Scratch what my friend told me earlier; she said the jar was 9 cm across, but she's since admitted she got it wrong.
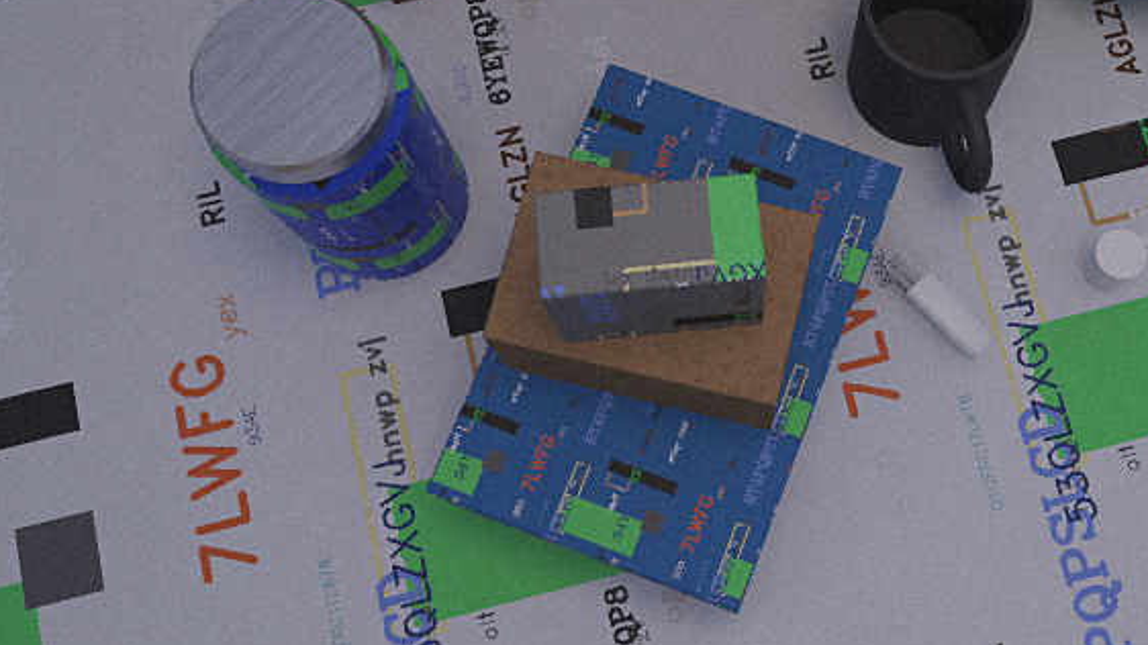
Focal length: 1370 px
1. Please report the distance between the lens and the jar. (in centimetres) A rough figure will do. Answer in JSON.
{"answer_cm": 47}
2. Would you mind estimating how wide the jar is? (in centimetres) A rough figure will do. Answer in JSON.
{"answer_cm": 7}
